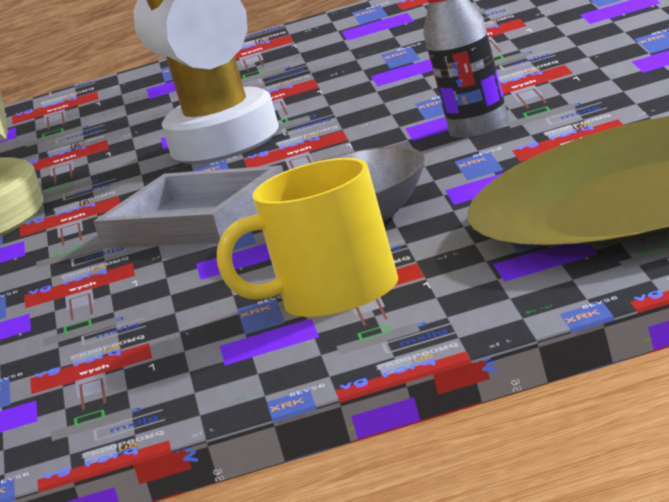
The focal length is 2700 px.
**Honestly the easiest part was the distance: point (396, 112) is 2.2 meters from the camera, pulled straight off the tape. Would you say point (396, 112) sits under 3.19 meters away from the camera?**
yes

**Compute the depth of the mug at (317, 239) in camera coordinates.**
The camera is 1.77 meters from the mug at (317, 239).

